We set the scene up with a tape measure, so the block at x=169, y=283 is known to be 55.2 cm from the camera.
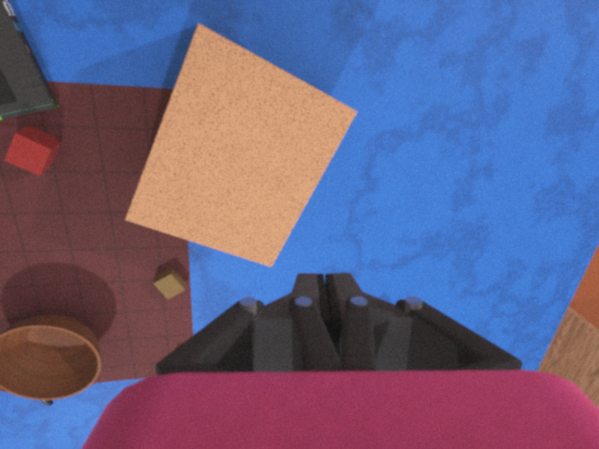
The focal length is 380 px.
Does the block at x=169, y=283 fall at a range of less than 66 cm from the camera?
yes

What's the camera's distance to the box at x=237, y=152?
39 cm.

